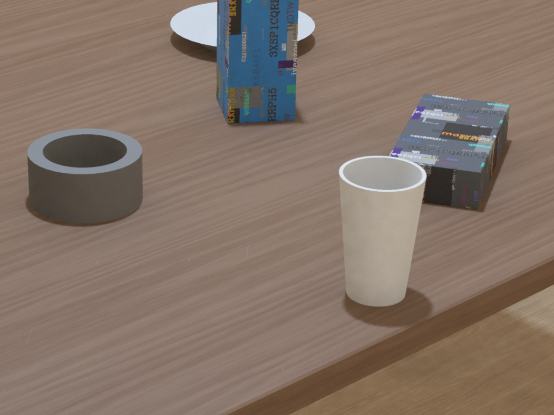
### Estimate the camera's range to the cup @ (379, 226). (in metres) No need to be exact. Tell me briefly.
Estimated at 1.3 metres.

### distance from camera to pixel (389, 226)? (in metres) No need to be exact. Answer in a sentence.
The depth is 1.3 metres.

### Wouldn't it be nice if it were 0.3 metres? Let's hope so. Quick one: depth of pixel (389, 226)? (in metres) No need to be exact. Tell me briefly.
1.3 metres from the camera.

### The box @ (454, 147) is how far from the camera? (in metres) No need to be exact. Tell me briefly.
Approximately 1.5 metres.

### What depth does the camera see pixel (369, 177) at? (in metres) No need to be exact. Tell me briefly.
Close to 1.3 metres.

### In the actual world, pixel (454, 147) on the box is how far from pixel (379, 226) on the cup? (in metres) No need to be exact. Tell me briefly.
About 0.3 metres apart.

